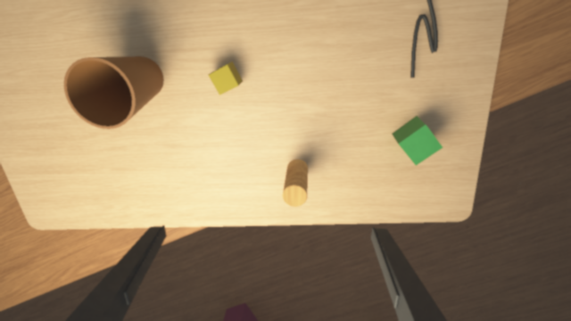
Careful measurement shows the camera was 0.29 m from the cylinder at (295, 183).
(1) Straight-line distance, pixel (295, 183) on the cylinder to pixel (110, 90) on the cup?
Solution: I get 0.181 m.
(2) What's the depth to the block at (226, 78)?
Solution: Depth: 0.29 m.
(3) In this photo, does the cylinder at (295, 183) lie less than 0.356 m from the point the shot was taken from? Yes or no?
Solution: yes
